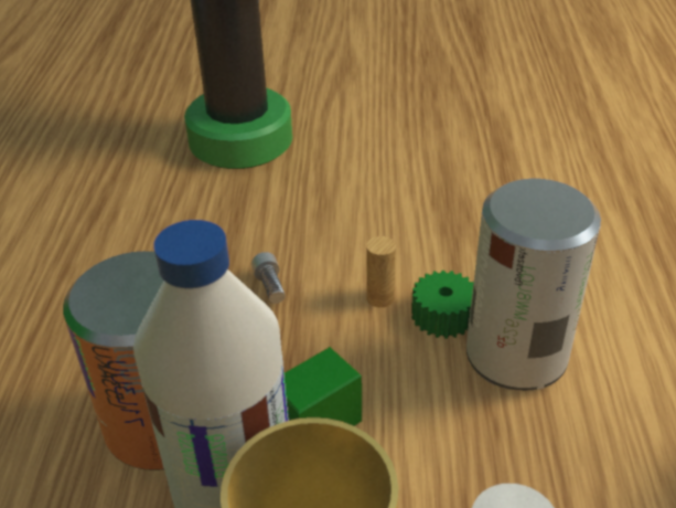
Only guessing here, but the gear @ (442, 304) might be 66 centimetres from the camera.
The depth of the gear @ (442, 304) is 56 centimetres.
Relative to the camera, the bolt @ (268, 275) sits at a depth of 59 centimetres.
